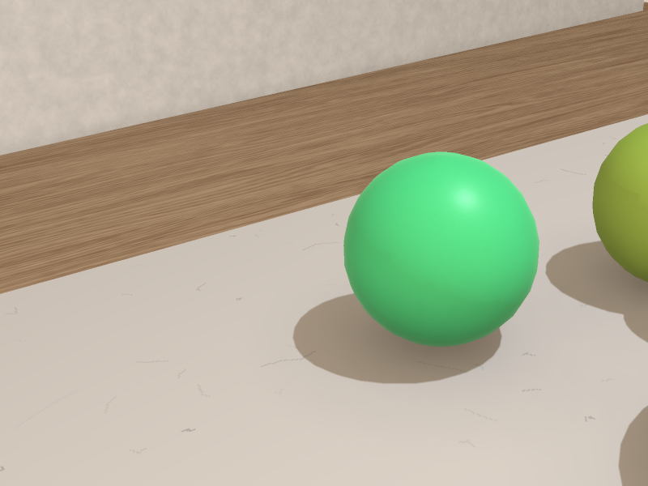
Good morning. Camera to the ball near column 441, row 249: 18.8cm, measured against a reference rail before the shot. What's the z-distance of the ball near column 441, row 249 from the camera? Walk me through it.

Depth = 18.8 cm (given)
No estimate is needed, so the answer is 18.8 cm.
